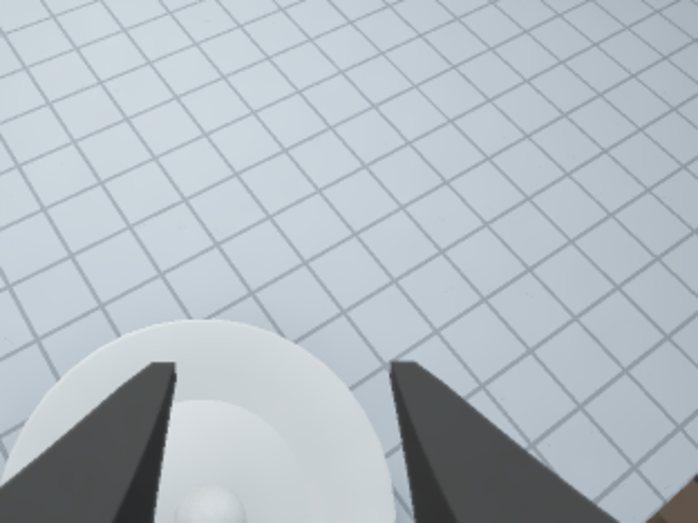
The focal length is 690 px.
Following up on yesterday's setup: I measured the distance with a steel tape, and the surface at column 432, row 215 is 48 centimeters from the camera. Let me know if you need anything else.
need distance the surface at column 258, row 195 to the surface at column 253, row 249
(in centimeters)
Straight line: 4.2 centimeters.
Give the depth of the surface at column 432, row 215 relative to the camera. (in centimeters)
That's given as 48 centimeters.
